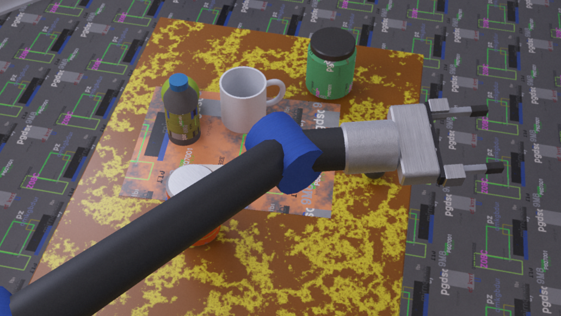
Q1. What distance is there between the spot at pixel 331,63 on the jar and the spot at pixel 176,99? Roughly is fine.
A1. 27 centimeters

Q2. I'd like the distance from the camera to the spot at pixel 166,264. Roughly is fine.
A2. 106 centimeters

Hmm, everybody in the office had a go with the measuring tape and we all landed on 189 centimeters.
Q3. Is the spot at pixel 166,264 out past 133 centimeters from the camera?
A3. yes

